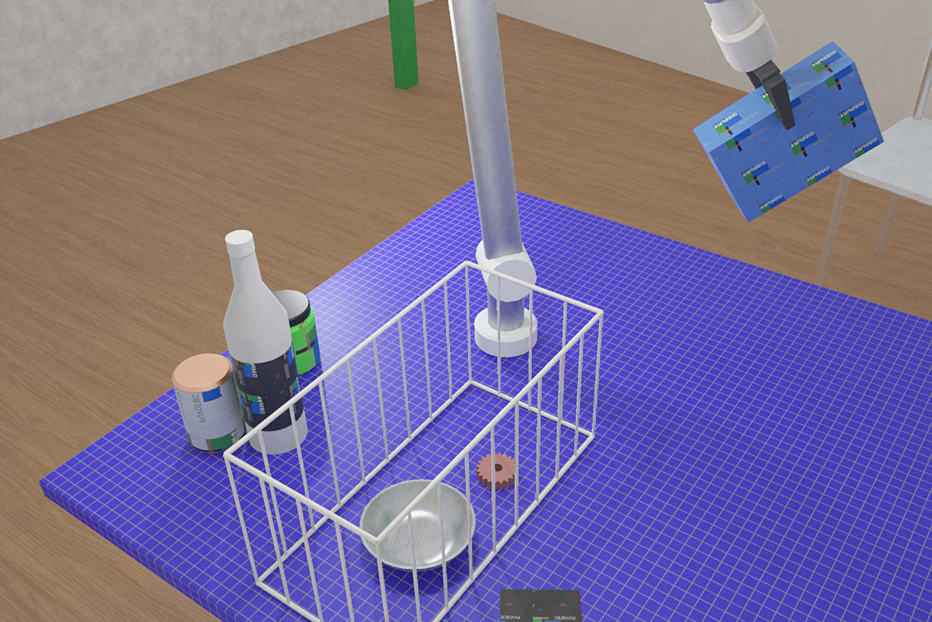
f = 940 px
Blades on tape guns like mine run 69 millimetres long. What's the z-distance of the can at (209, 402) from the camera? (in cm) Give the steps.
Actual span ≈ 7.0 cm
Endpoints: (180, 410), (238, 396)
Span in pixels = √((238 − 180)² + (410 − 396)²) = 60 px
Distance from the camera = focal length × actual span ÷ span in pixels = 940 × 7.0 ÷ 60 = 109.7 cm
